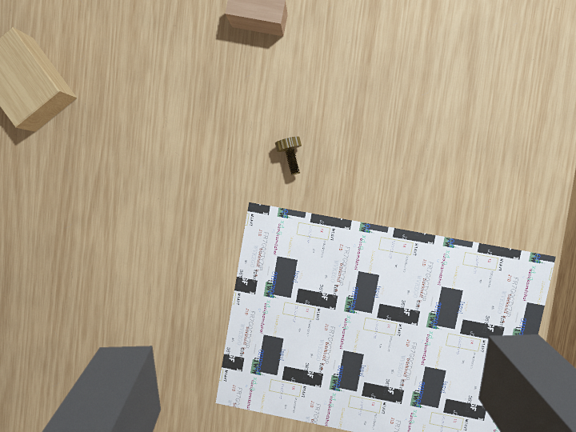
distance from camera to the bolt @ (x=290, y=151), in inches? around 14.4 inches
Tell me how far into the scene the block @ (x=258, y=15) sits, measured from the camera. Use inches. around 13.7 inches
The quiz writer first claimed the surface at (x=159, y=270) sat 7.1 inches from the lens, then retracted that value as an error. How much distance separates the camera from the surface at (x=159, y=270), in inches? around 15.7 inches
